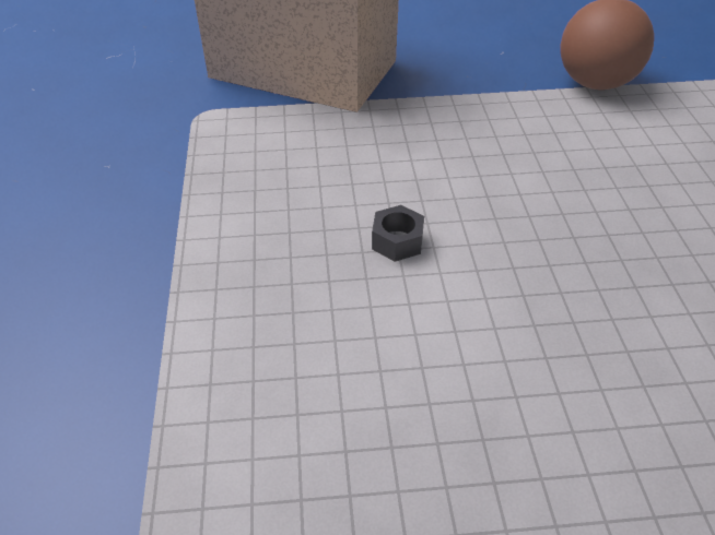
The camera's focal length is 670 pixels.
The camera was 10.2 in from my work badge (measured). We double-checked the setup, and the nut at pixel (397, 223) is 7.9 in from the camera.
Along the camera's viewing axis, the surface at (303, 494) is 5.7 in out.
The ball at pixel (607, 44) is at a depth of 9.2 in.
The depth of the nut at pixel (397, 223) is 7.9 in.
